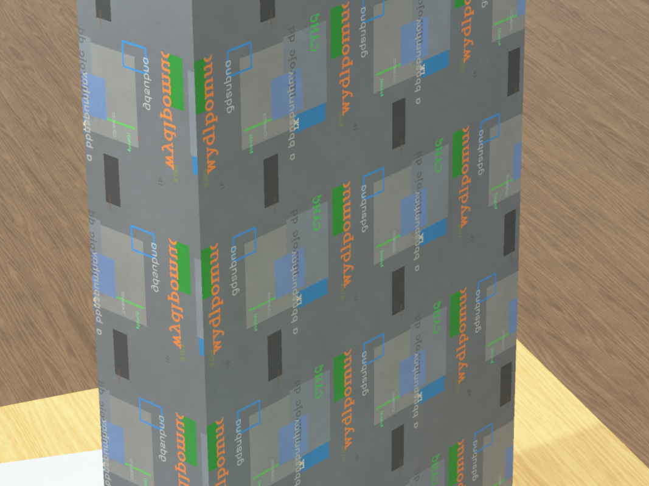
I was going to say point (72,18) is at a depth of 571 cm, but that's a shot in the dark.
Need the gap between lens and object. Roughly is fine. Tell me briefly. The depth at point (72,18) is 437 cm.
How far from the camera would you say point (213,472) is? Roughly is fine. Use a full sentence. Seen from the camera, point (213,472) lies at a depth of 89 cm.
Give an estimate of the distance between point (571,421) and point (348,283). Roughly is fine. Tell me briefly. The Euclidean distance from point (571,421) to point (348,283) measures 27 cm.
